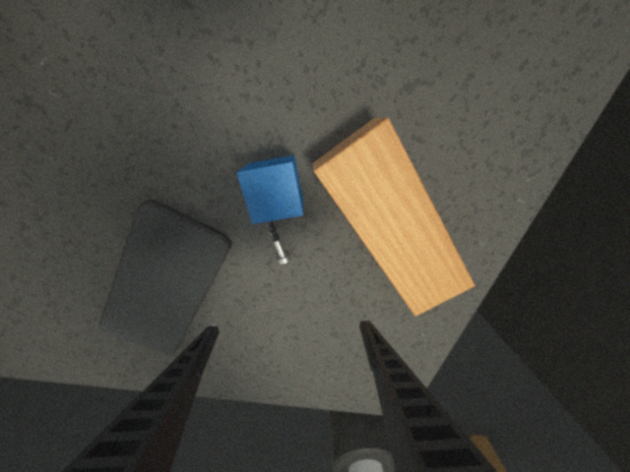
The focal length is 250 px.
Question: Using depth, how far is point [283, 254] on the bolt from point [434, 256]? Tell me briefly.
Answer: Roughly 11.7 centimeters.

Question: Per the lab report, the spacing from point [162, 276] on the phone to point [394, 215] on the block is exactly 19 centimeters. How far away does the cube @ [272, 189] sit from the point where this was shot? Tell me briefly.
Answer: Depth: 15.1 centimeters.

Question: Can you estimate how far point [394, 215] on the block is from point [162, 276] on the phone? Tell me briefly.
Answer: It's 19 centimeters.

